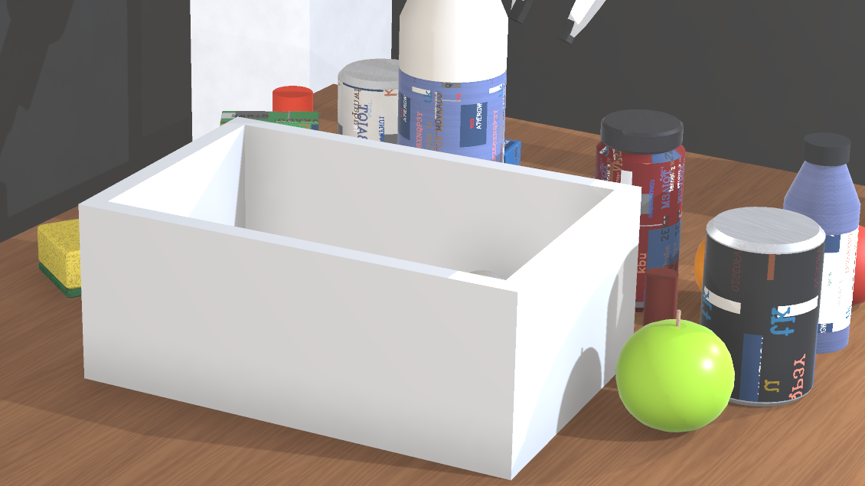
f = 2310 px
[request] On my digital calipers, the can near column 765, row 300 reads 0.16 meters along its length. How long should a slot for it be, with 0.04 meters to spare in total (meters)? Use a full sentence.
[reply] That would be 0.2 meters.
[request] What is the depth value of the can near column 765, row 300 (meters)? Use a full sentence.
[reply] The distance from the camera to the can near column 765, row 300 is 1.81 meters.
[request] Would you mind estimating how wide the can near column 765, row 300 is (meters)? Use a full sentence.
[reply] The width of the can near column 765, row 300 is 0.09 meters.
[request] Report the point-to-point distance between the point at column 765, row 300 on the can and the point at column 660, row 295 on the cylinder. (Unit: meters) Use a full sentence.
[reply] The vector from the point at column 765, row 300 on the can to the point at column 660, row 295 on the cylinder has a length of 0.14 meters.
